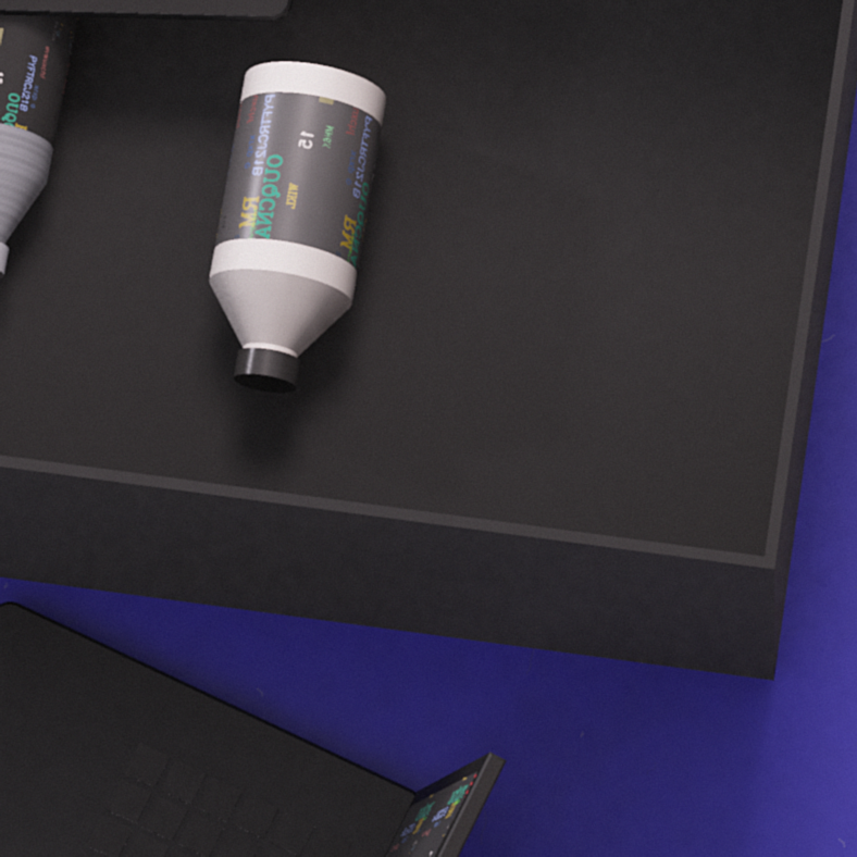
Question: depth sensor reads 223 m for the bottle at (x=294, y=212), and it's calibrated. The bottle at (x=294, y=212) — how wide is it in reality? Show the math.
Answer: 223 m can't be right, so I'll go by the picture.
Distance from the camera ≈ 223.1 cm
Edges: (221, 216), (362, 240)
Size in pixels = √((362 − 221)² + (240 − 216)²) = 143 px
Focal length ≈ 4710 px
Physical size = distance from the camera × size in pixels / focal length = 223.1 × 143 / 4710 = 6.8 cm
